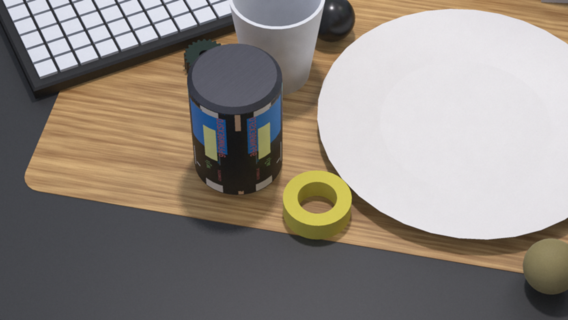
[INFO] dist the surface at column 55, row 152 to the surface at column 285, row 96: 8 inches
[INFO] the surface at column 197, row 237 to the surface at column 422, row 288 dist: 7 inches
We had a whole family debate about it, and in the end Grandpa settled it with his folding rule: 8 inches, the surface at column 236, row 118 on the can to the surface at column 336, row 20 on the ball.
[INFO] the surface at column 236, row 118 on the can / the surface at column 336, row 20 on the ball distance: 8 inches
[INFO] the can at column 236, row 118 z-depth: 38 inches
